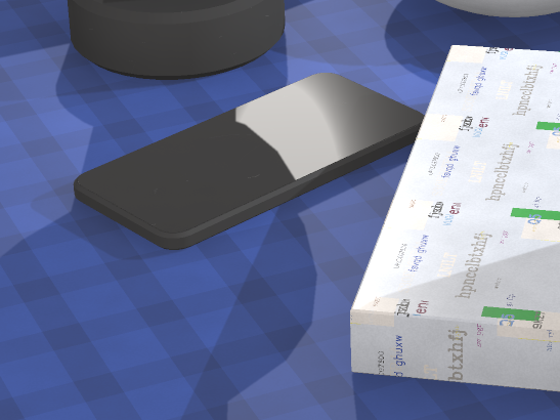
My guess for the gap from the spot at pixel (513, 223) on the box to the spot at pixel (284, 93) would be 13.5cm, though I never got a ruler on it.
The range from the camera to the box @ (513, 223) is 94.3cm.
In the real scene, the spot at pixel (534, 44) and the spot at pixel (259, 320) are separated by 27.6cm, point to point.
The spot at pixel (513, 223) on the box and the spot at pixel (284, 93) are 18.7cm apart.
